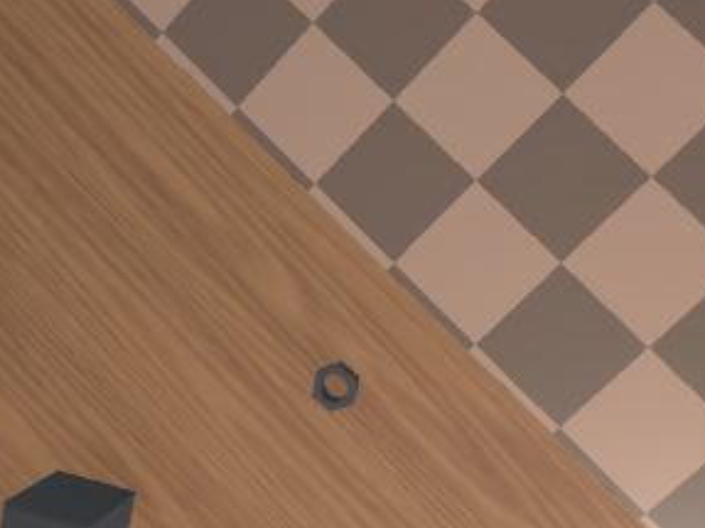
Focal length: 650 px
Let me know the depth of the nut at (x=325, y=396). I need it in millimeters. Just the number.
300
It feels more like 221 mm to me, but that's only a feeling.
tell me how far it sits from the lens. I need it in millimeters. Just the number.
300
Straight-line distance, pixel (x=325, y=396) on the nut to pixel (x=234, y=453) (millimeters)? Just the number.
57
